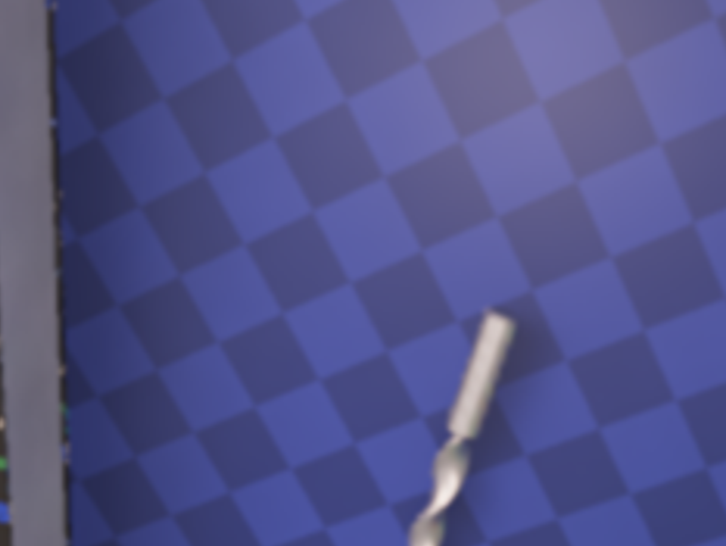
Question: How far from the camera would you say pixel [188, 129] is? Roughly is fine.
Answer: approx. 24 cm

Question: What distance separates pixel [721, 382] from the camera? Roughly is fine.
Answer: approx. 24 cm

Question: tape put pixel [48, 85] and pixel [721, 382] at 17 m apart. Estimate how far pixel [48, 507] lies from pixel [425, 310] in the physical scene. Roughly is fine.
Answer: approx. 12 cm

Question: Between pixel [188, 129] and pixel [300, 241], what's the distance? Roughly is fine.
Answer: approx. 4 cm

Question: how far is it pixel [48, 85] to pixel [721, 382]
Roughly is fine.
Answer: That 17 m doesn't fit this picture. I'd estimate 17 cm.

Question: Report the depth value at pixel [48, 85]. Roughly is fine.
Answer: approx. 25 cm

